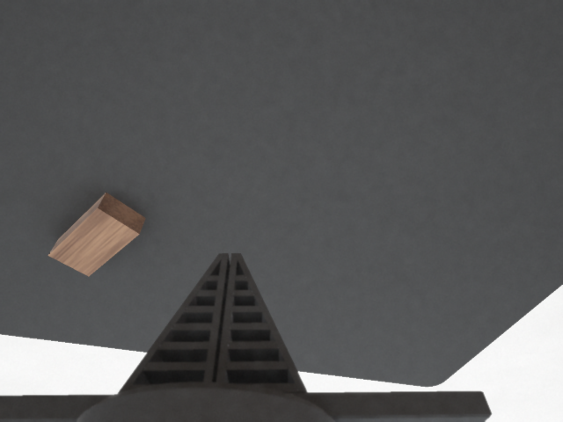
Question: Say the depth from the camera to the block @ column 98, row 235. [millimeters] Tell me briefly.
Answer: The block @ column 98, row 235 sits about 200 mm away.

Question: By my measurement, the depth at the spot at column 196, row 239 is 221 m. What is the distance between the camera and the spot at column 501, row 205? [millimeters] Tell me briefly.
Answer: That's 209 mm.

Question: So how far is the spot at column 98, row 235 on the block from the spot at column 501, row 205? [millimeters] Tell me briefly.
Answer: Around 223 mm.

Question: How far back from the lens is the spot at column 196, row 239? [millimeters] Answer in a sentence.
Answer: I think there's been a mix-up: it looks like 221 mm, not 221 m.

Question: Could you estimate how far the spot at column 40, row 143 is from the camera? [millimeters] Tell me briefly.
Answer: 178 mm, roughly.

